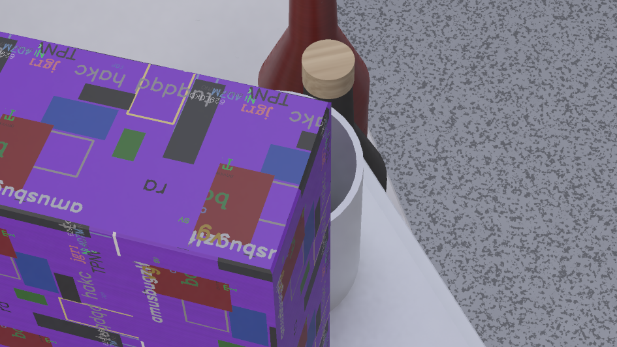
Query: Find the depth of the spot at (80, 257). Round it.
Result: About 0.35 m
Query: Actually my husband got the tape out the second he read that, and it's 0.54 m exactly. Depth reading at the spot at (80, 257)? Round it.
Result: 0.54 m
